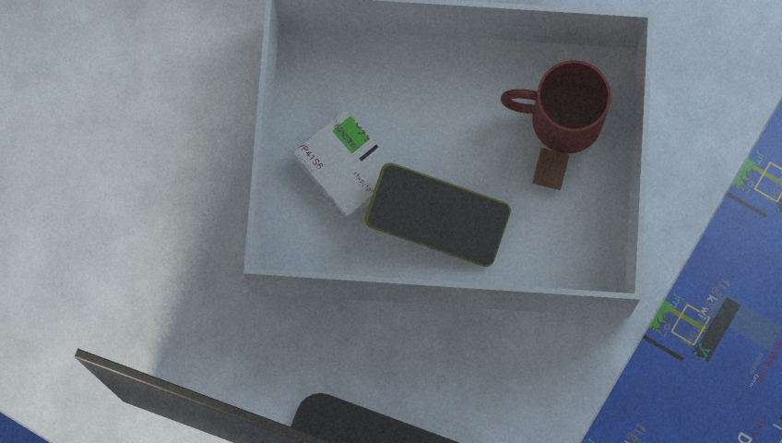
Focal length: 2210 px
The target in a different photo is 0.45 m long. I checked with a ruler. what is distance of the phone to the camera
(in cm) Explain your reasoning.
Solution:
Actual size: about 14.7 cm
Edges: (374, 192), (502, 236)
Size in the image = sqrt((502 - 374)^2 + (236 - 192)^2) = 135 px
Depth = focal length * actual size / size in the image = 2210 * 14.7 / 135 = 240.6 cm
